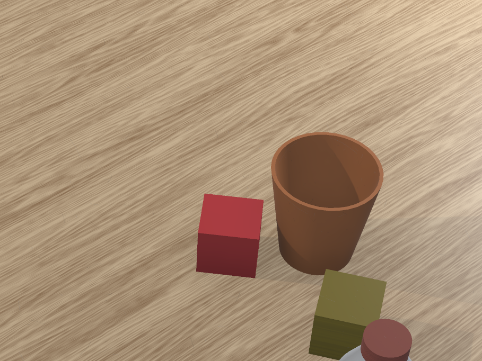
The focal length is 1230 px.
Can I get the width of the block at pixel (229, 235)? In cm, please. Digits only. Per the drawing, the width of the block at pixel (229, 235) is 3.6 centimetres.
3.6
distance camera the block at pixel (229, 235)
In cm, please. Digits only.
71.1
